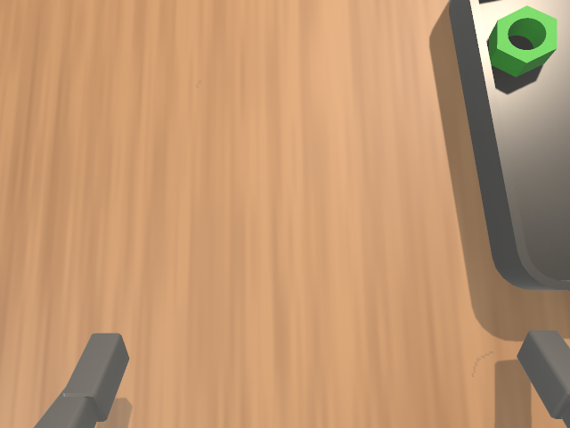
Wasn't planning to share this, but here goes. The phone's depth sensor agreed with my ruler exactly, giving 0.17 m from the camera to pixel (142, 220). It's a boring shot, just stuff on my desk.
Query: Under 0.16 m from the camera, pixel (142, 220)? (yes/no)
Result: no
